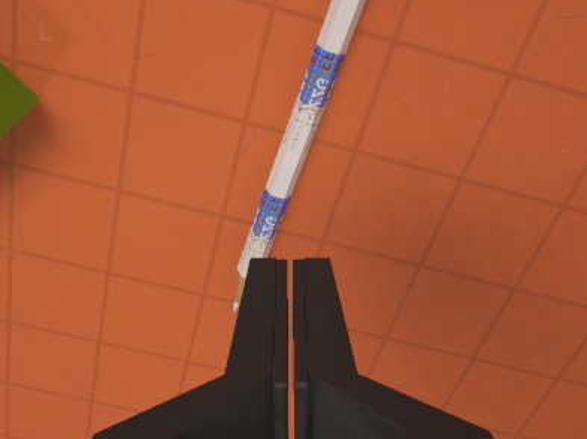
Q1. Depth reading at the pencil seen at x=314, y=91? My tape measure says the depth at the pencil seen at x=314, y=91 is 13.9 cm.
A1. 13.9 cm.

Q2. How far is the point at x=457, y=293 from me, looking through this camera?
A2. ~17.7 cm.

